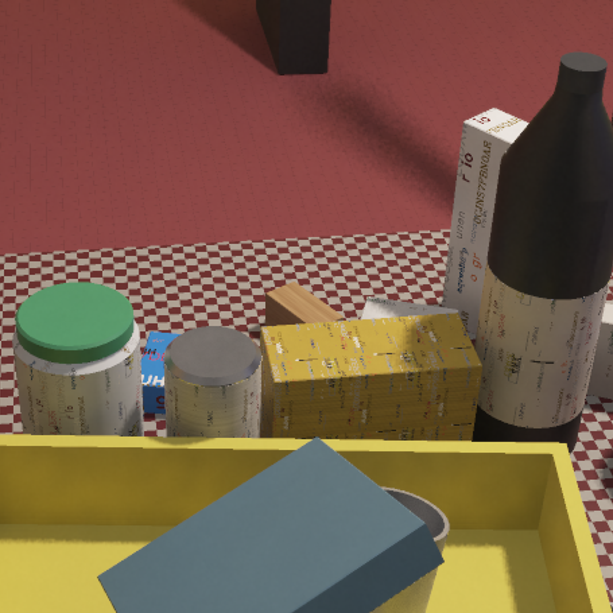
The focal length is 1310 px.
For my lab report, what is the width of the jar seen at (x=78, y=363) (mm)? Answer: 82 millimeters
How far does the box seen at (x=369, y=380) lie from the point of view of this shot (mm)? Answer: 913 millimeters
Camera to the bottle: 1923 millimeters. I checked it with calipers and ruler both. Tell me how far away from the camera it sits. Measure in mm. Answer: 1923 millimeters
